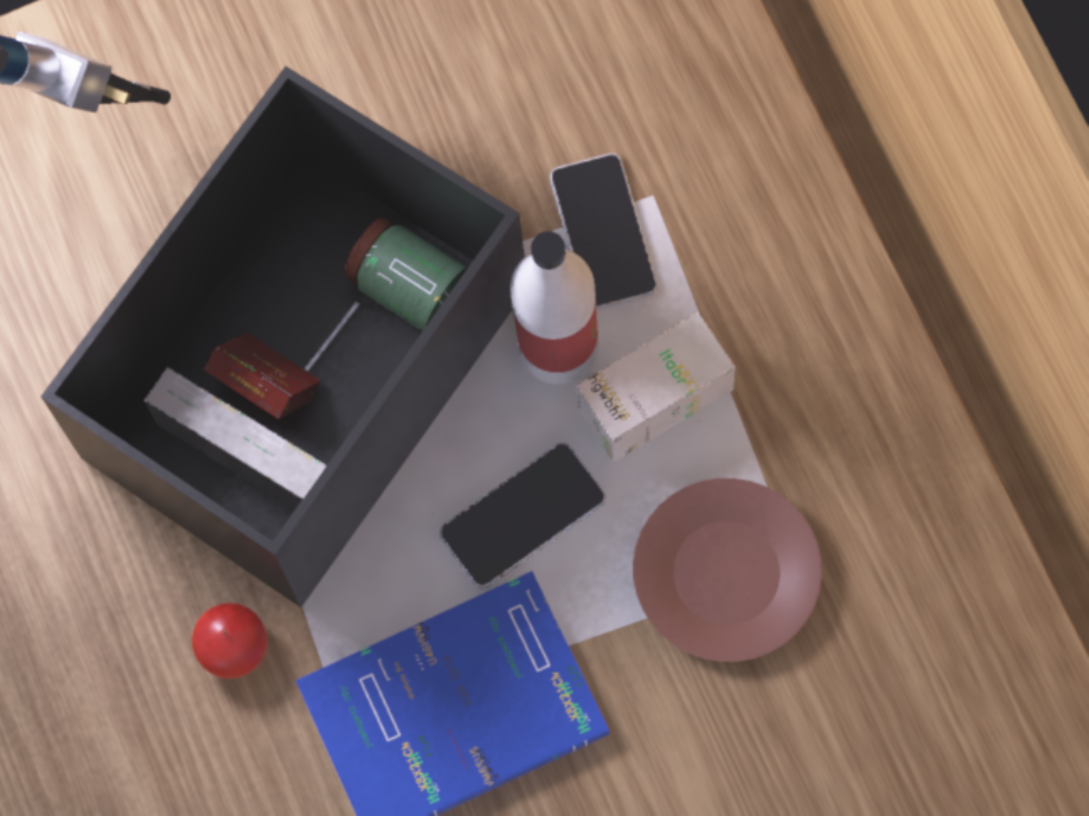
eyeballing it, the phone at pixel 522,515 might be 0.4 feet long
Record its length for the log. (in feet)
0.5
